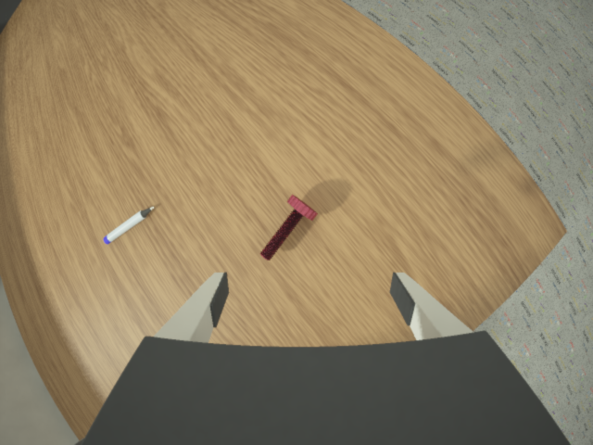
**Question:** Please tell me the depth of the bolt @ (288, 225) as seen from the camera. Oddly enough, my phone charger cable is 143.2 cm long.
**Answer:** 25.9 cm

